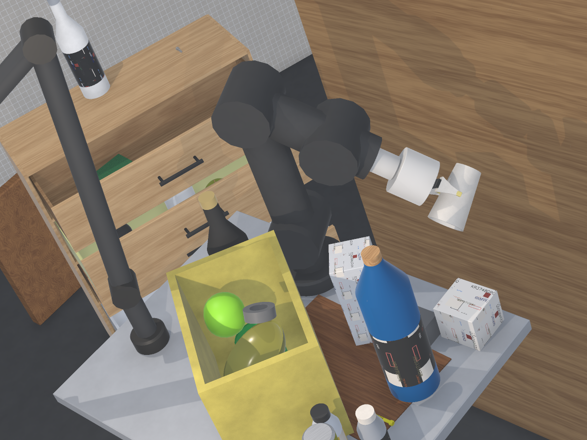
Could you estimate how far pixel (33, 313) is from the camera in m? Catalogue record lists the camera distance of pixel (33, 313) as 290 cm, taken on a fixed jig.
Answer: 2.9
